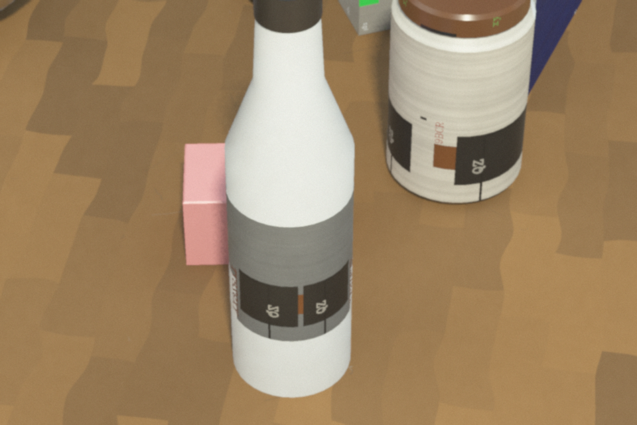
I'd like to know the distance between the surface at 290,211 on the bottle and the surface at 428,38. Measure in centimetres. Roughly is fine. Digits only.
16

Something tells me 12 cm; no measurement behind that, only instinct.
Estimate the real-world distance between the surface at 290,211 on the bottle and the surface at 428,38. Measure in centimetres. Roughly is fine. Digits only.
16

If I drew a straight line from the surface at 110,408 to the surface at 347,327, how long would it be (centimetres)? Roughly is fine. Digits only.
12

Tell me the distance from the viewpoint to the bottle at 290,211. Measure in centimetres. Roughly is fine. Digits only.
87

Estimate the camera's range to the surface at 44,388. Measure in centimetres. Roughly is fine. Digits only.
95

